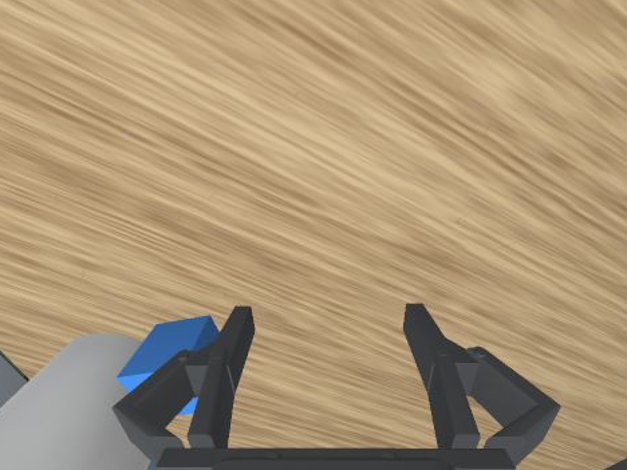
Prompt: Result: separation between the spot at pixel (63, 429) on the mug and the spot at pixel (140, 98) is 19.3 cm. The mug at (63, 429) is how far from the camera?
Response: 15.6 cm

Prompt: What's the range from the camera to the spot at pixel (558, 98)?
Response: 13.2 cm

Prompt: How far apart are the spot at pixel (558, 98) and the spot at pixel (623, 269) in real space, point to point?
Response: 13.2 cm

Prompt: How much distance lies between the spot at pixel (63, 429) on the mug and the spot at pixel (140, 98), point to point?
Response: 19.3 cm

